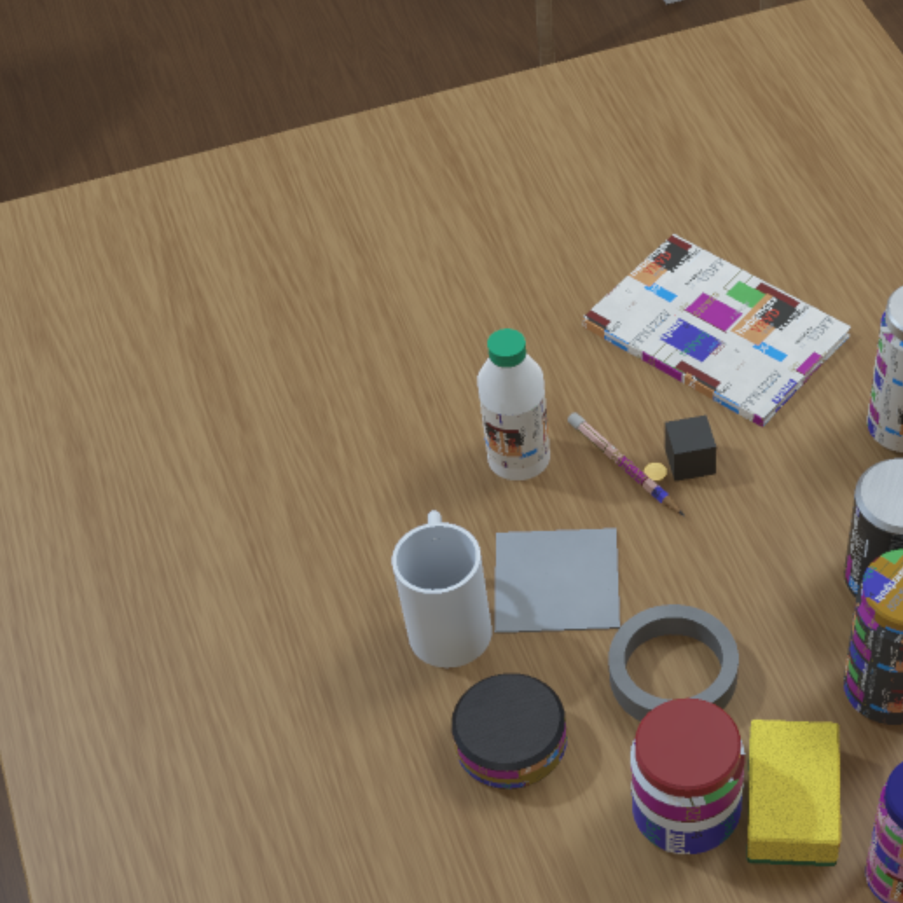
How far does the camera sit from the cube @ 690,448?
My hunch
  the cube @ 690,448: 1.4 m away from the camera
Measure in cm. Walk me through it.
Physical size ~ 4.2 cm
Endpoints: (666, 452), (716, 443)
Size in pixels = sqrt((716 - 666)**2 + (452 - 443)**2) = 51 px
Focal length ~ 1720 px
Distance from the camera = focal length * physical size / size in pixels = 1720 * 4.2 / 51 = 141.6 cm
